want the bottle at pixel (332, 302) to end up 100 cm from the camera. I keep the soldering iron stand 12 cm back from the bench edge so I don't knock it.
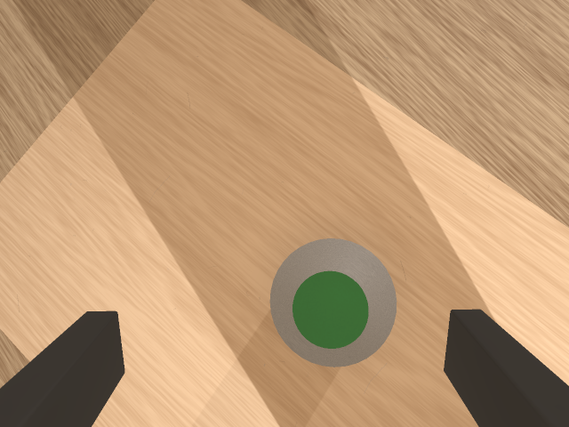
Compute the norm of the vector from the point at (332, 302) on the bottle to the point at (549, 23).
~28 cm

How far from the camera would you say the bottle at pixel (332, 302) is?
~15 cm

